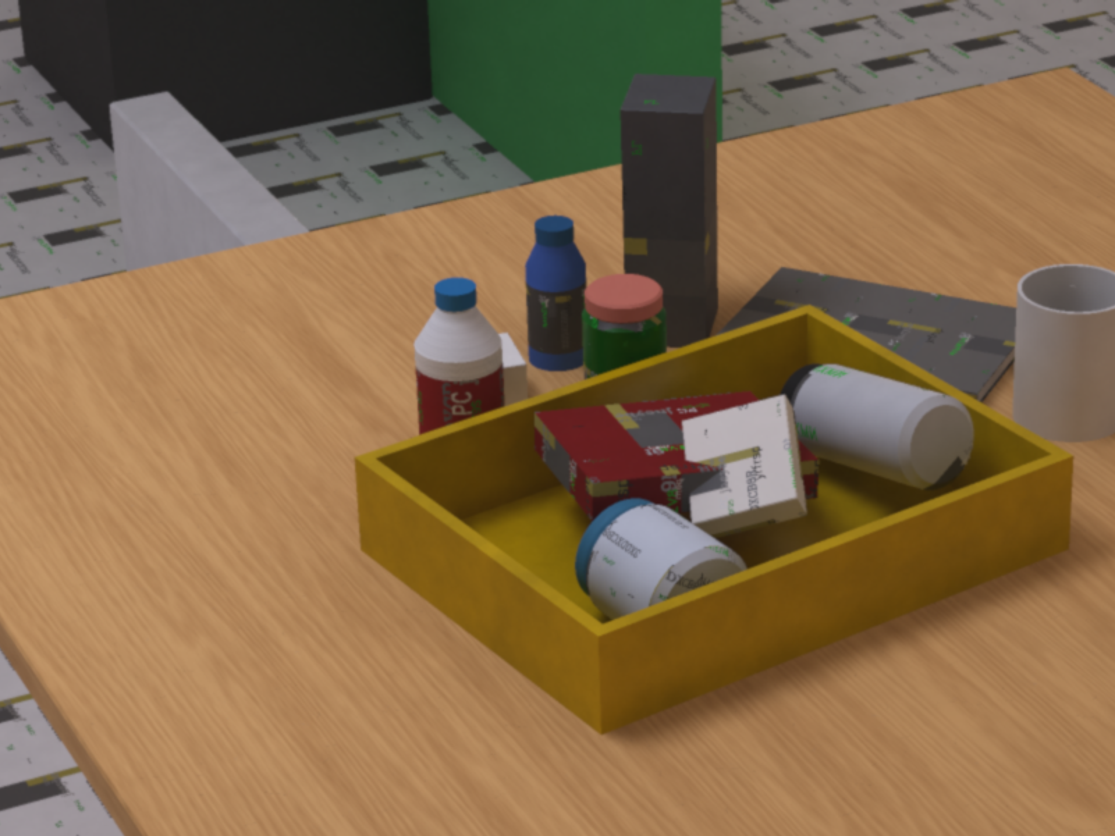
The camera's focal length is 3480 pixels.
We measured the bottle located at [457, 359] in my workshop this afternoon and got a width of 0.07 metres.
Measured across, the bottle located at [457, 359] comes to 0.07 metres.
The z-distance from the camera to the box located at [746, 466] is 2.65 metres.
